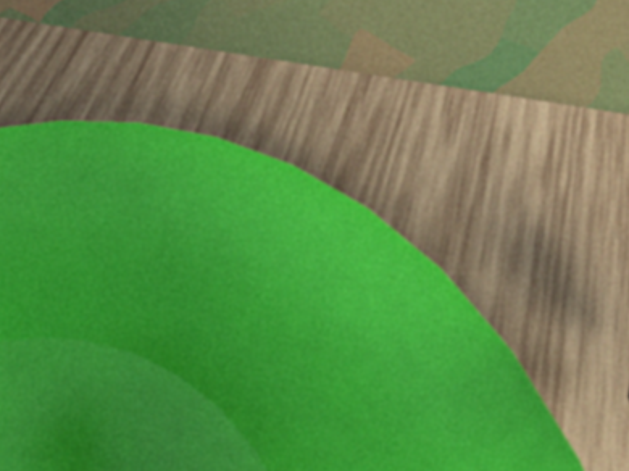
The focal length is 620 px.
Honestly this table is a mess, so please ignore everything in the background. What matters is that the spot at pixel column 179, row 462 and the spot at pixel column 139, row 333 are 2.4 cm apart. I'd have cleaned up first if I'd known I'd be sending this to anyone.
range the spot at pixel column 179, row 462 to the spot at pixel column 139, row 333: 2.4 cm
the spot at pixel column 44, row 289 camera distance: 12 cm
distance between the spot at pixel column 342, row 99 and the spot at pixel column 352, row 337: 6.1 cm
